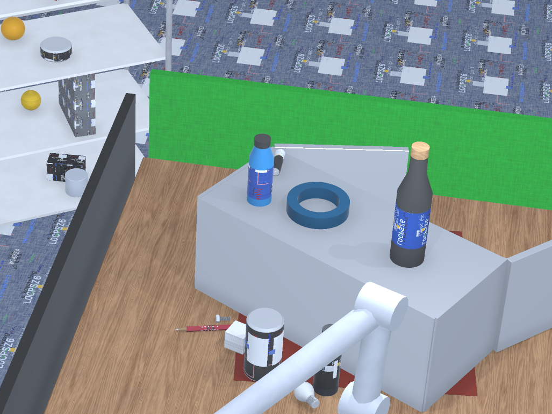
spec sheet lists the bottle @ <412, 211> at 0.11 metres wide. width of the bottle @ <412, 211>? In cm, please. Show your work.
Physical span ≈ 11.0 cm (given)
So the width is 11.0 cm.
